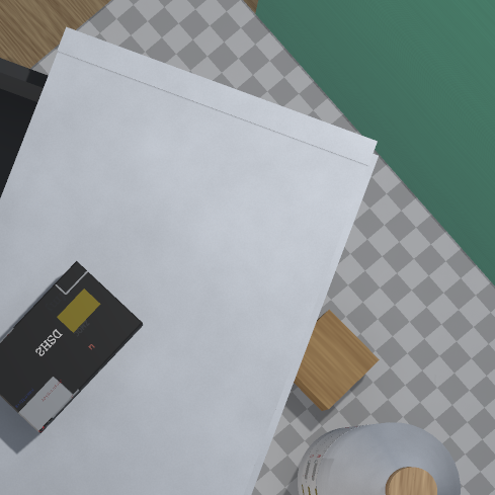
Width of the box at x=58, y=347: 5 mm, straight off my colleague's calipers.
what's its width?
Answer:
I think there's been a mix-up: it looks like 5 cm, not 5 mm.
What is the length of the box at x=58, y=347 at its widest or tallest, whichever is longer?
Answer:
approximately 8.2 cm
